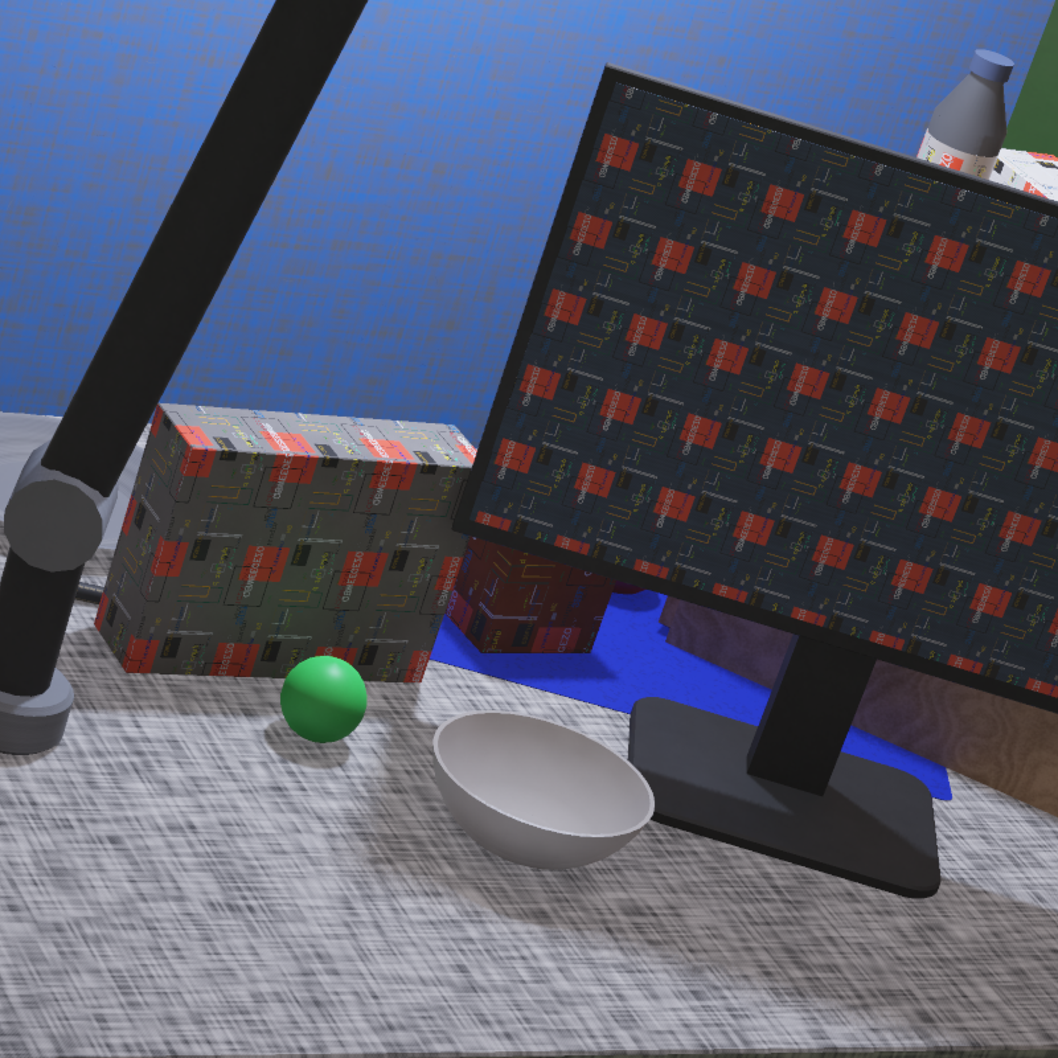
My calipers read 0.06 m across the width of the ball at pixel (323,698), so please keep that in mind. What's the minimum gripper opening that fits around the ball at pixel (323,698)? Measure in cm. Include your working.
Physical size = 6.0 cm (as stated)
Answer: 6.0 cm
